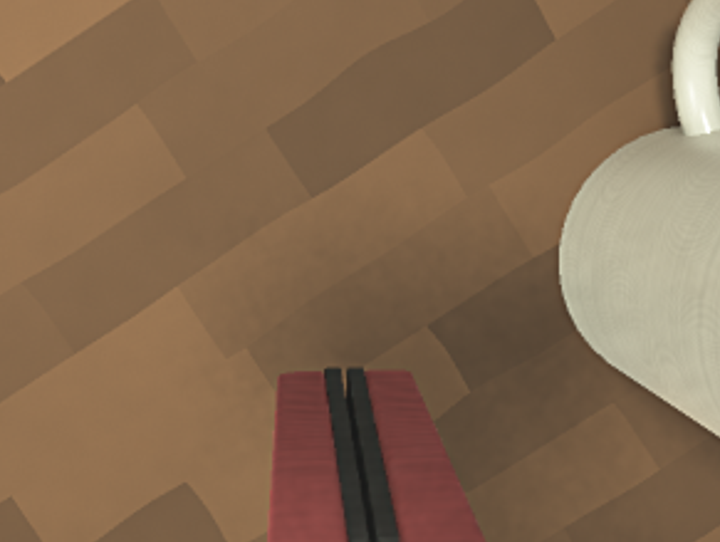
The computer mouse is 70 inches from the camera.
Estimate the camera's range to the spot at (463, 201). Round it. 10 inches
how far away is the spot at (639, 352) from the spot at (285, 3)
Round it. 5 inches
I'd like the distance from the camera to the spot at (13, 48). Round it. 9 inches
